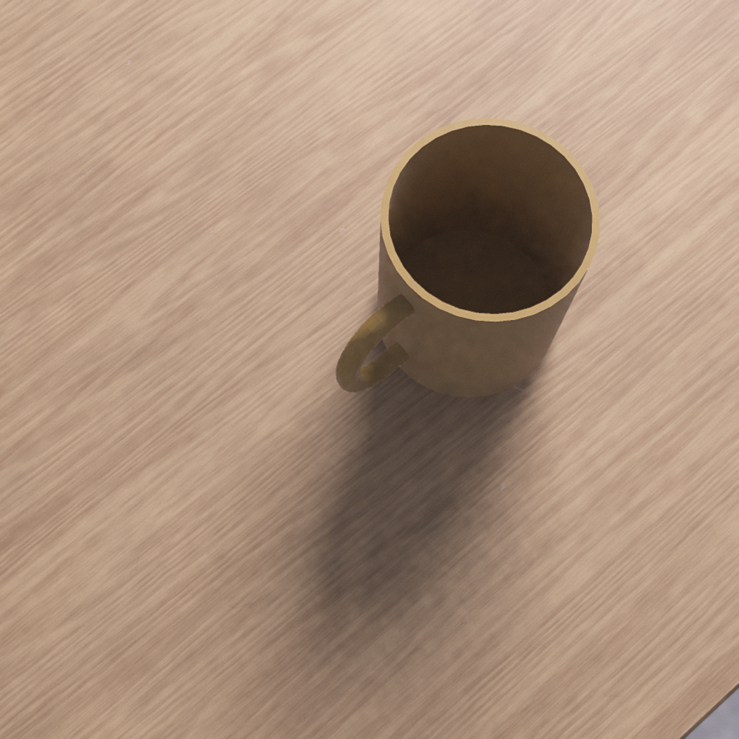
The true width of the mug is 8 centimetres.
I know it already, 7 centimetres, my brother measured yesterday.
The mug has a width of 7 centimetres.
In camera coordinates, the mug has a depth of 53 centimetres.
